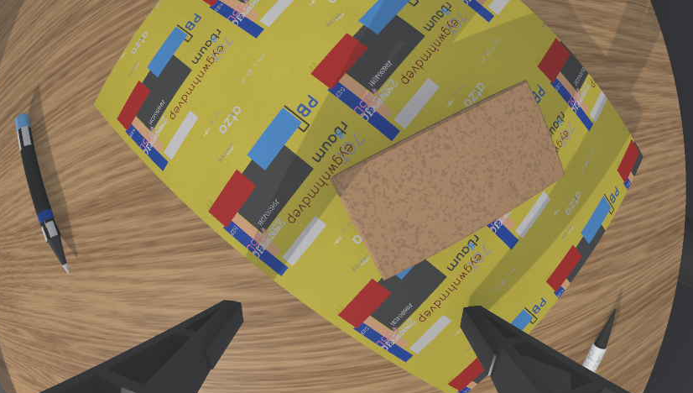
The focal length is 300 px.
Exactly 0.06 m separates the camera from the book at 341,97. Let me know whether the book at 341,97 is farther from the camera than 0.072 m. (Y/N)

N

